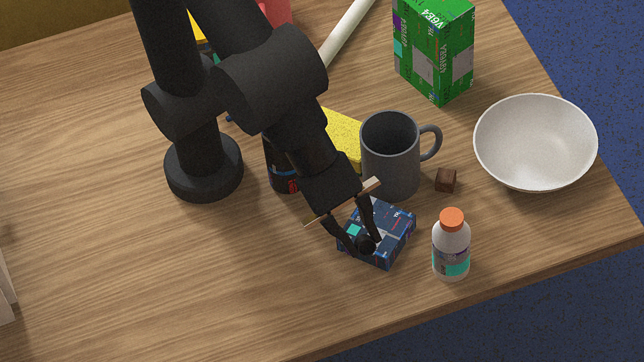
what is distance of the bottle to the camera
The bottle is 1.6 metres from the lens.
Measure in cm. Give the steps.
Distance = 160.0 cm, as given
So the depth is 160.0 cm.
